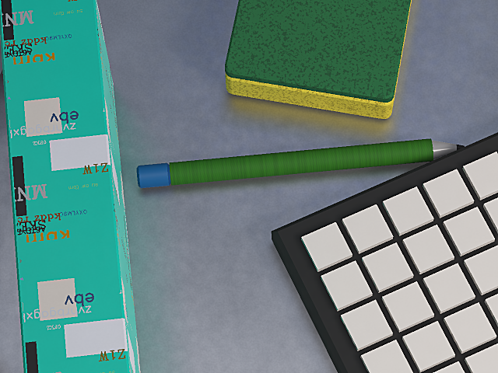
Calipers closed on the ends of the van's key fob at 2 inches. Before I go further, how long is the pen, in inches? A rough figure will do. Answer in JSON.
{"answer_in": 6}
